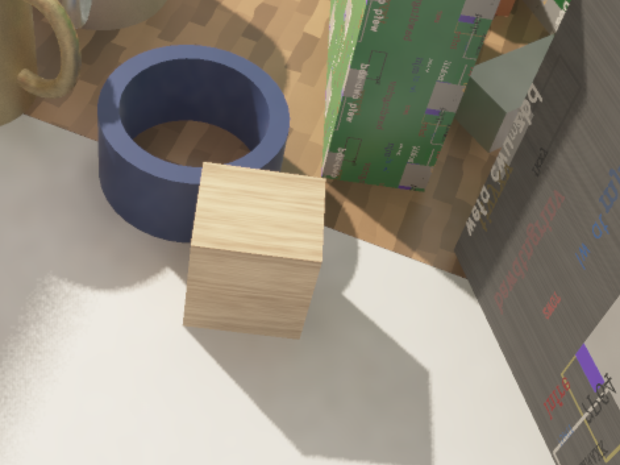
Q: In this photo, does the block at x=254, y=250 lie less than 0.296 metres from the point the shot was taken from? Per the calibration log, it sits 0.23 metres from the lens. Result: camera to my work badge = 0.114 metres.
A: yes
